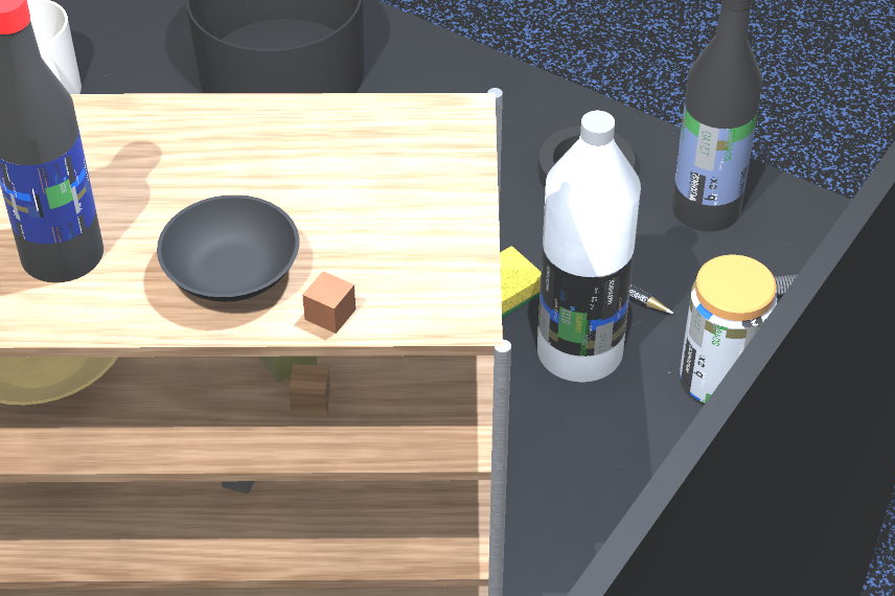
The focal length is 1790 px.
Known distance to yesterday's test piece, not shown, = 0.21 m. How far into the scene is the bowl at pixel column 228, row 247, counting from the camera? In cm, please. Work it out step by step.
True size ≈ 9.9 cm
Opposite edges: (157, 248), (298, 248)
Size in the image = 298 - 157 = 141 px
Depth = focal length · true size / size in the image = 1790 · 9.9 / 141 = 125.7 cm
